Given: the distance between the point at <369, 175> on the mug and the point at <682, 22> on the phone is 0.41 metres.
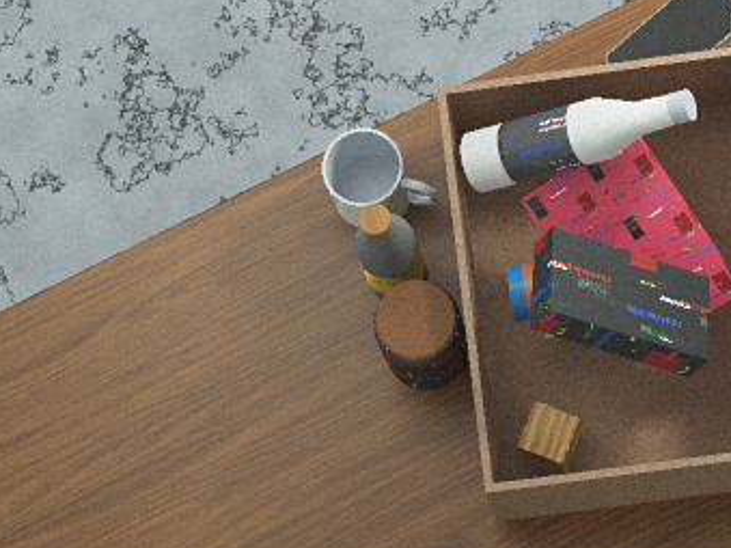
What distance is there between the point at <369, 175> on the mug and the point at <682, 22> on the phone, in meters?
0.41 metres

